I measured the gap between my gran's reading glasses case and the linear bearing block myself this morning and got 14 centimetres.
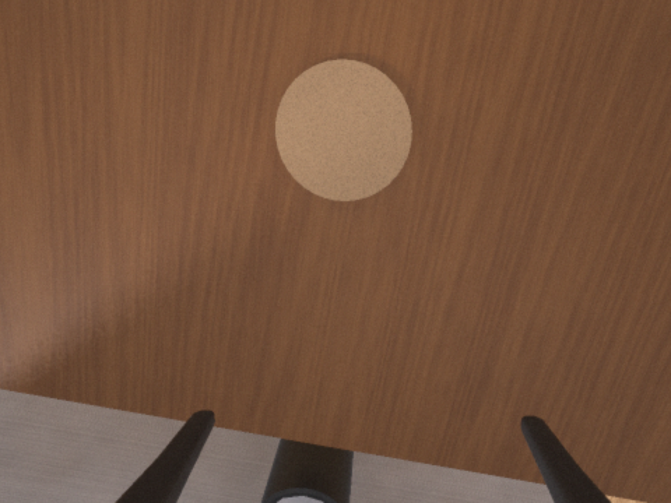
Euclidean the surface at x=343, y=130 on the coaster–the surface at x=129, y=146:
16.8 centimetres
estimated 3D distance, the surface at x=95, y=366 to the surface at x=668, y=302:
50.8 centimetres
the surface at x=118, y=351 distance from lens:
41.6 centimetres
